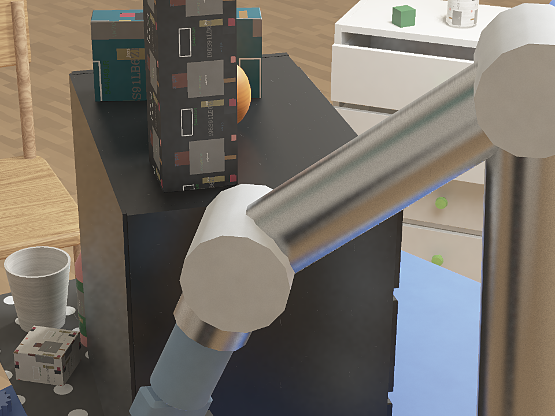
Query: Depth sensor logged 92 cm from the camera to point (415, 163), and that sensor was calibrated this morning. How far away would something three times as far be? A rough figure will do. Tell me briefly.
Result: Going by the figure you gave, it's 276 cm.
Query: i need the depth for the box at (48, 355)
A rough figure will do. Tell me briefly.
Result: The camera is 152 cm from the box at (48, 355).
